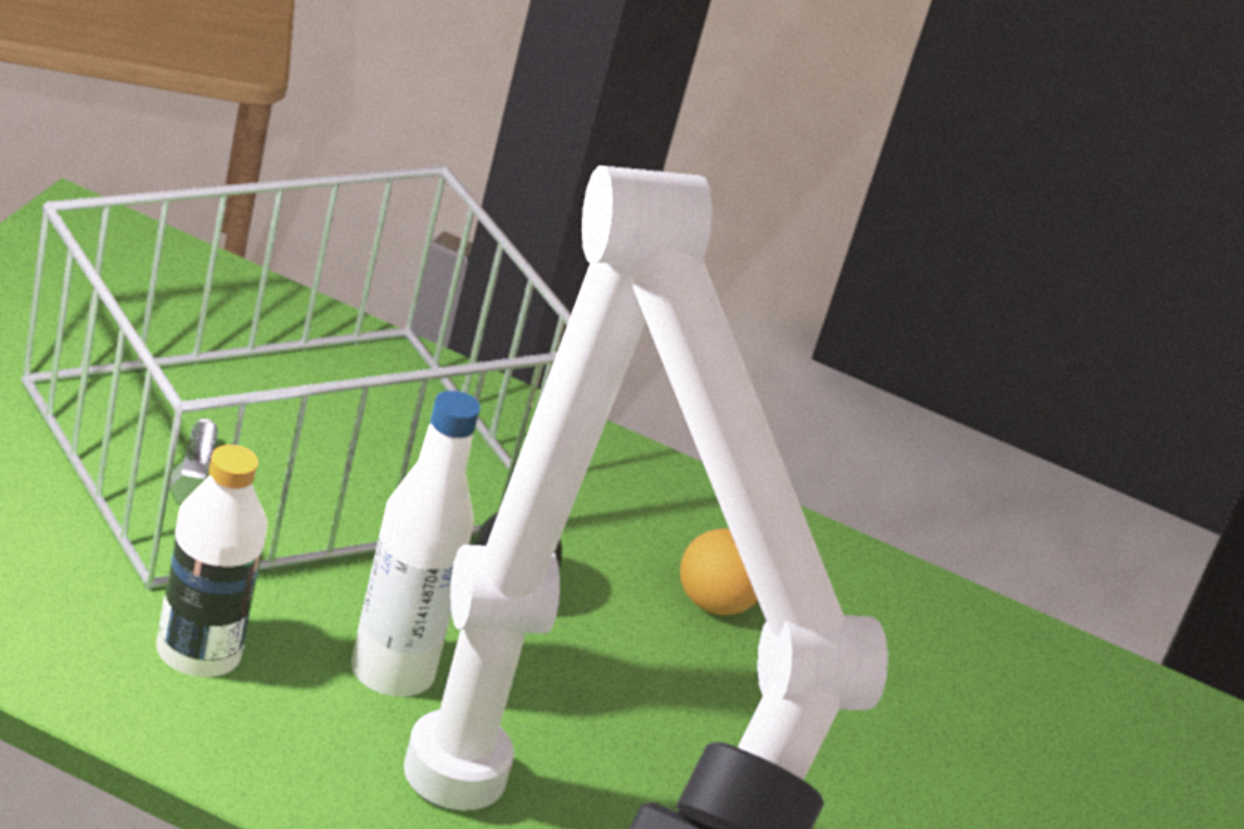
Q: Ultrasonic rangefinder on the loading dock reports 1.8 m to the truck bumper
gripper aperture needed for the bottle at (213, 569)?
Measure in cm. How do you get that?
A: Distance from the camera ≈ 189.9 cm
Edge pixels: (173, 552), (257, 569)
Span in pixels = √((257 − 173)² + (569 − 552)²) = 86 px
Focal length ≈ 2840 px
Real span = distance from the camera × span in pixels / focal length = 189.9 × 86 / 2840 = 5.8 cm
